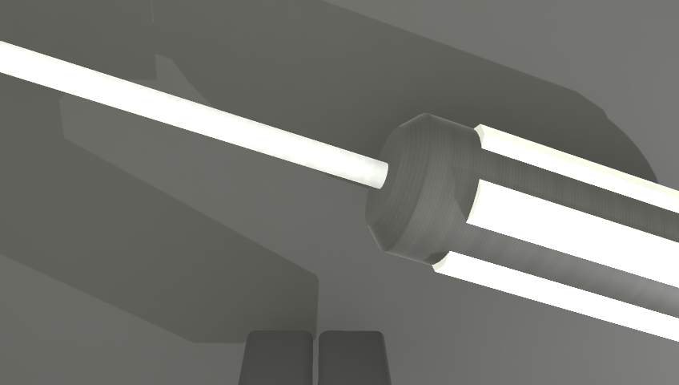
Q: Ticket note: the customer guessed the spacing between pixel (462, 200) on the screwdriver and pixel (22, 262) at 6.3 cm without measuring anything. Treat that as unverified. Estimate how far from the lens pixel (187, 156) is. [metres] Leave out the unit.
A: 0.091
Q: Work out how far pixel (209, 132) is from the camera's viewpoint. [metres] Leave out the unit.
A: 0.076
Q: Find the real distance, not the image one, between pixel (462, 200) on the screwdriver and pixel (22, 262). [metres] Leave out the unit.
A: 0.077
